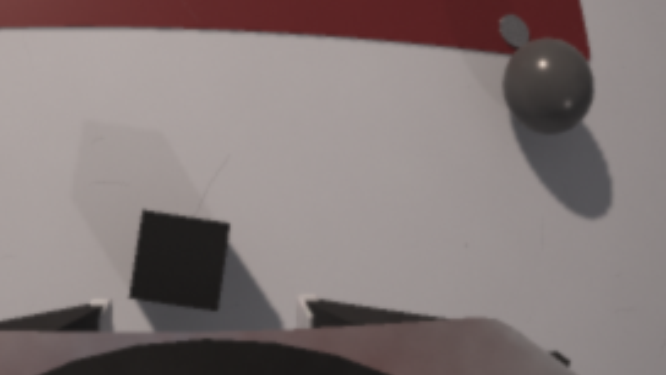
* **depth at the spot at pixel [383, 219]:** 33 cm
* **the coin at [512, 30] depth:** 37 cm
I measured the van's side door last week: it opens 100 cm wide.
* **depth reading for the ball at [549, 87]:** 32 cm
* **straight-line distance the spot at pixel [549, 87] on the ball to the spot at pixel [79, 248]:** 27 cm
